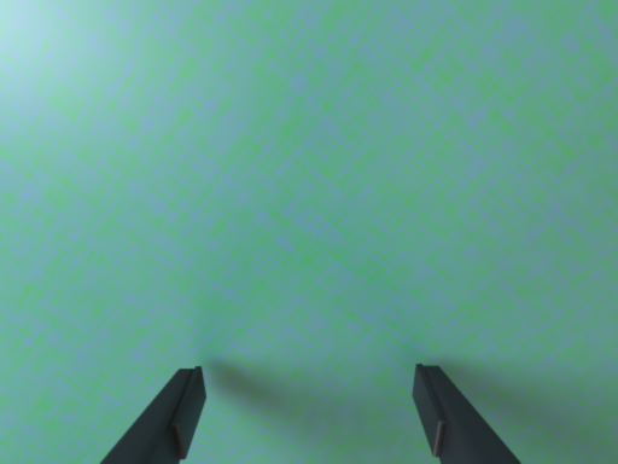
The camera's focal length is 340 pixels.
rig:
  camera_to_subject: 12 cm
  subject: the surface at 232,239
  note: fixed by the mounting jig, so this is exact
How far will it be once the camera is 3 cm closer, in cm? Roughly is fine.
9 cm.
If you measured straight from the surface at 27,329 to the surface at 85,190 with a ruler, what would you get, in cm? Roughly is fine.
7 cm.
